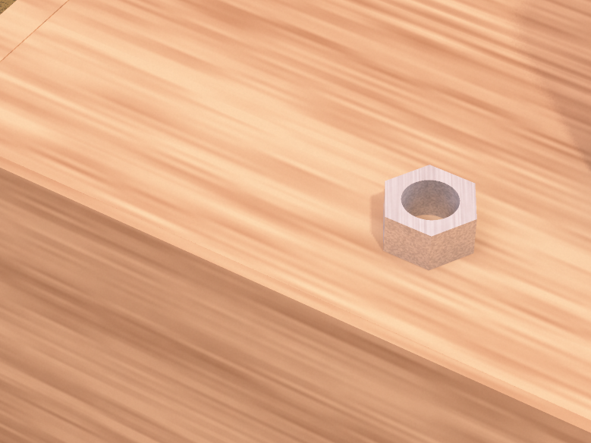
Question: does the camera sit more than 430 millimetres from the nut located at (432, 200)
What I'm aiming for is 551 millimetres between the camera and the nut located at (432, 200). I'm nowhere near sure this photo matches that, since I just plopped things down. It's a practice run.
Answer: Yes

